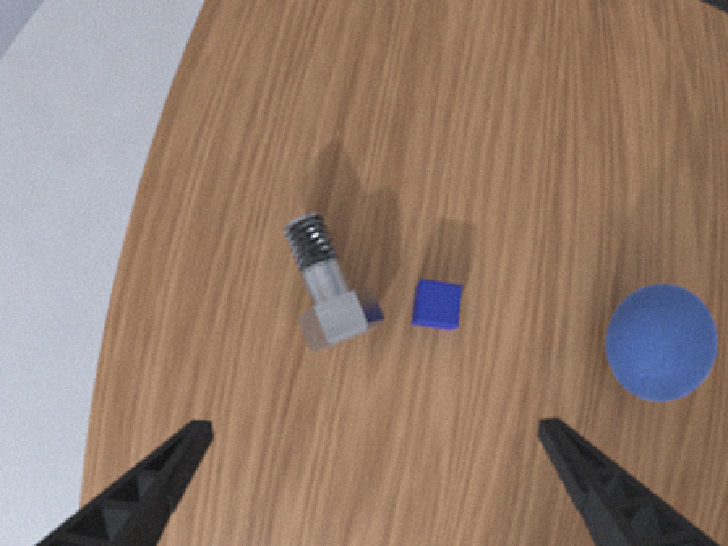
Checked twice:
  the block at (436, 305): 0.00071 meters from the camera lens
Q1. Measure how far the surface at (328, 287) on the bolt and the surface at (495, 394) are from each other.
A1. 0.096 meters.

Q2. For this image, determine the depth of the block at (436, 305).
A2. About 0.223 meters, going by the photo. Is 0.00071 meters a typo?

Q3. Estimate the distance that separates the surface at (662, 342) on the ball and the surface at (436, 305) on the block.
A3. 0.102 meters.

